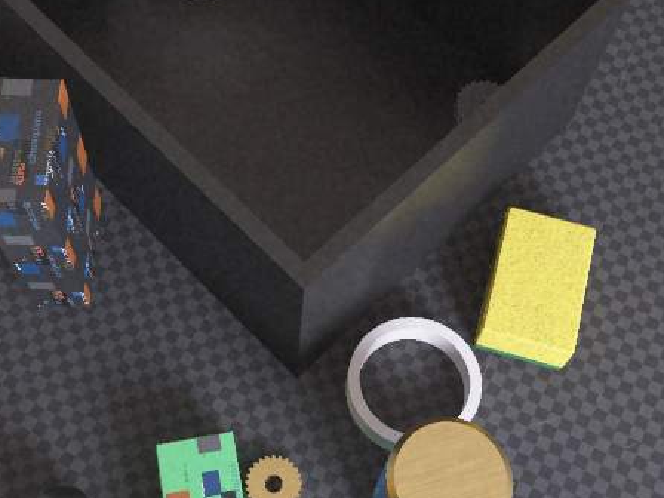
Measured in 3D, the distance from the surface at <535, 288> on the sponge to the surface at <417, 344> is 0.093 m.
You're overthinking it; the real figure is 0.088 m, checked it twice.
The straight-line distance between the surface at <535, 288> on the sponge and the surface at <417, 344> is 0.088 m.
